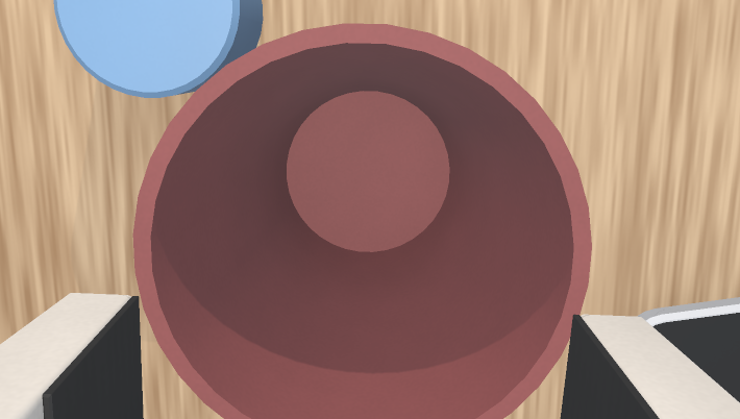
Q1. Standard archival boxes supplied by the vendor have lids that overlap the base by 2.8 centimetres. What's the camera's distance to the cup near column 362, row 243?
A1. Its depth is about 21 centimetres.

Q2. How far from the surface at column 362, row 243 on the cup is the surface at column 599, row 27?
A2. roughly 9 centimetres

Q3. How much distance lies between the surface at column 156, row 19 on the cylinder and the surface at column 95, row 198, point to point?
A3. roughly 7 centimetres

